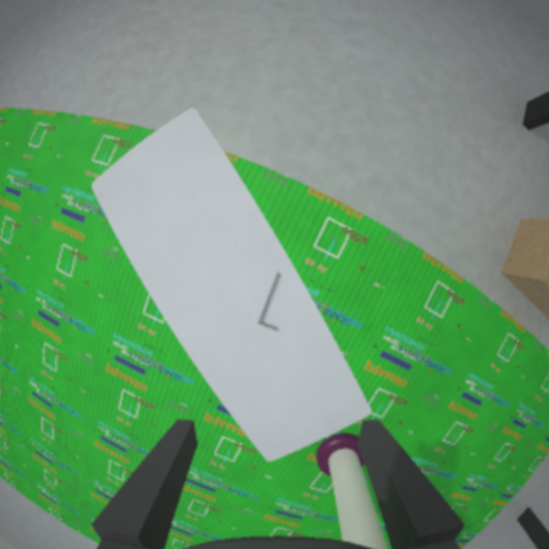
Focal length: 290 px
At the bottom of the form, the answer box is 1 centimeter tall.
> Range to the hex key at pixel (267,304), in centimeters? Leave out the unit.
40.4
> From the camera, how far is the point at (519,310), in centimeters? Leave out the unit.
107.9
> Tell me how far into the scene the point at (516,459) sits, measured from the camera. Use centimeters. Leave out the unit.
42.1
